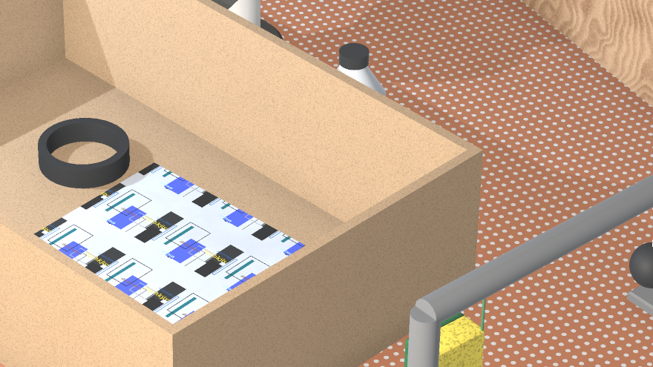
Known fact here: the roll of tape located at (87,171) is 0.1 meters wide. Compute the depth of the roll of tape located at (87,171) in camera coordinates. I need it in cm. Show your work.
Real size = 10.0 cm (your figure)
Edges: (38, 153), (129, 153)
Size in pixels = 129 - 38 = 91 px
Focal length ≈ 2690 px
Depth = focal length * real size / size in pixels = 2690 * 10.0 / 91 = 295.6 cm
